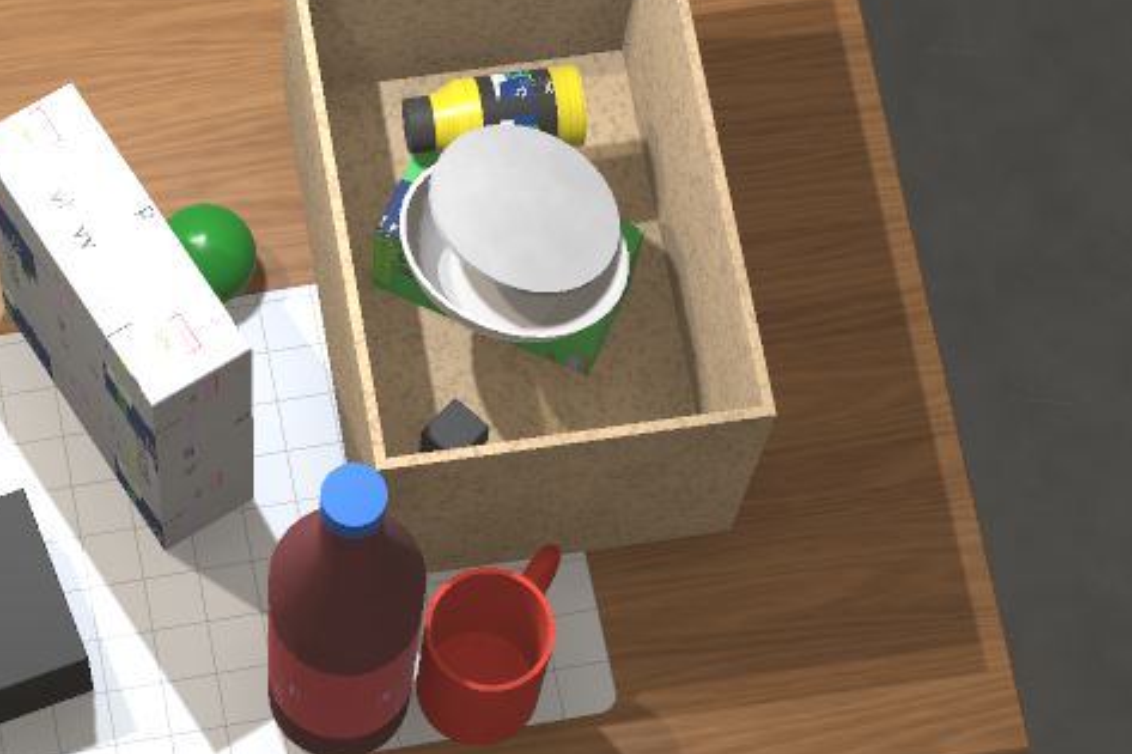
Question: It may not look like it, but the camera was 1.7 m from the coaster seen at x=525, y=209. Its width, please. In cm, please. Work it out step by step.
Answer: Depth = 170.0 cm (your figure)
Edge pixels: (454, 141), (593, 280)
Apparent size = √((593 - 454)² + (280 - 141)²) = 197 px
Focal length ≈ 3260 px
True size = depth · apparent size / focal length = 170.0 · 197 / 3260 = 10.3 cm
